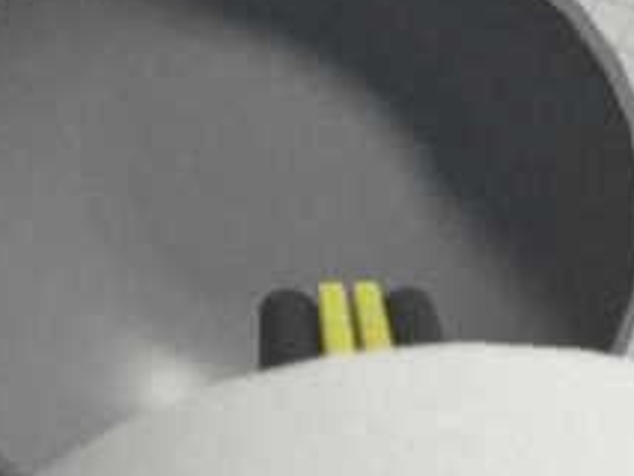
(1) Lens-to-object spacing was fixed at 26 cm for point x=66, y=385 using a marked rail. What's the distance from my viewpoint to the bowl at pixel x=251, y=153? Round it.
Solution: About 26 cm
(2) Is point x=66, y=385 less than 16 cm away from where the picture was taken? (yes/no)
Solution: No
